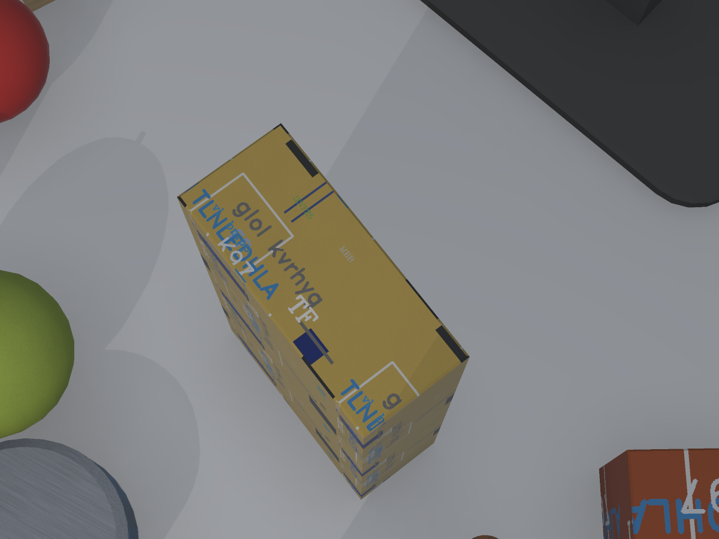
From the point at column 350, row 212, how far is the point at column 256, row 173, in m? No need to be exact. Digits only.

0.03

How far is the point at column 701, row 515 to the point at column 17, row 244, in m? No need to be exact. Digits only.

0.31

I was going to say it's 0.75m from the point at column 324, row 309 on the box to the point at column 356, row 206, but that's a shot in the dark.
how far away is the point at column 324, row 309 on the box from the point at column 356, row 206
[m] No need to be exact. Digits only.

0.21

